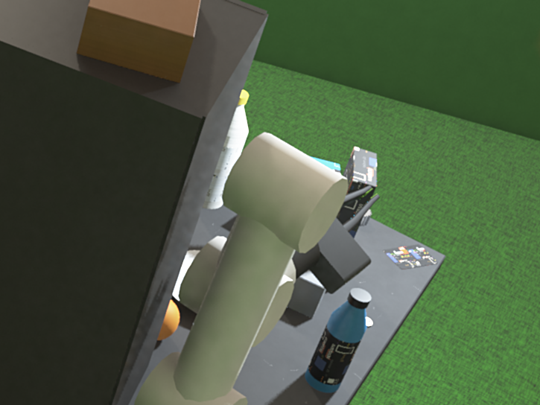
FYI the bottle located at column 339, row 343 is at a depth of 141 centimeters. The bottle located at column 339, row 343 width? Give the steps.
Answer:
Depth ≈ 141.0 cm (from the question)
Endpoints: (323, 332), (357, 347)
Apparent span = √((357 − 323)² + (347 − 332)²) = 37 px
Focal length ≈ 1280 px
Real span = depth × apparent span / focal length = 141.0 × 37 / 1280 = 4.1 cm
